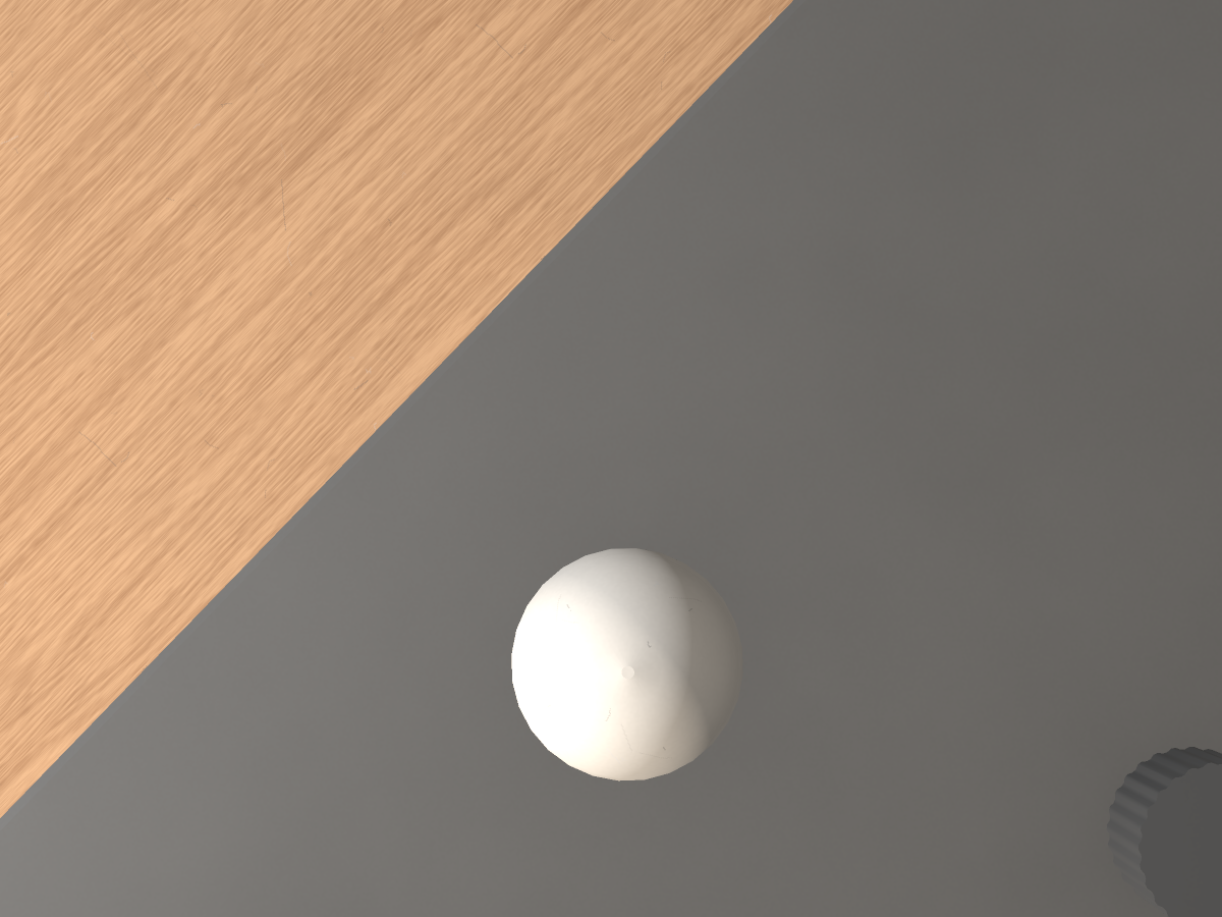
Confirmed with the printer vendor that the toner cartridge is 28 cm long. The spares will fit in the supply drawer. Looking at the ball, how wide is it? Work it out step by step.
Depth ≈ 35.8 cm
Edge pixels: (540, 739), (714, 589)
Span in the image = √((714 - 540)² + (739 - 589)²) = 230 px
Focal length ≈ 1980 px
Actual span = depth × span in the image / focal length = 35.8 × 230 / 1980 = 4.2 cm
